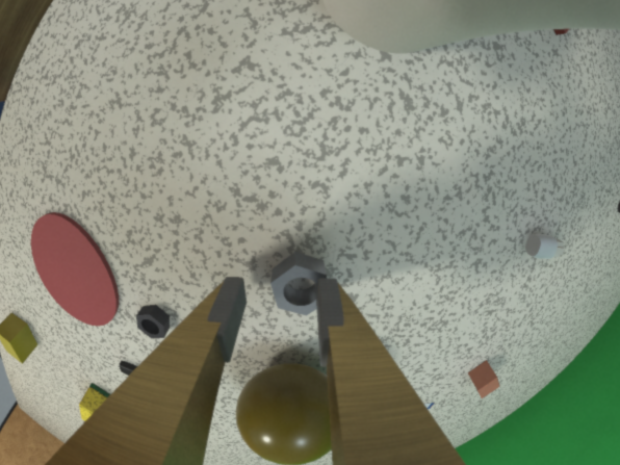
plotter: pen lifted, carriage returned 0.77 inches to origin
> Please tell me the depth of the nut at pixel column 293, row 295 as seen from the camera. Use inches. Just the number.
5.1
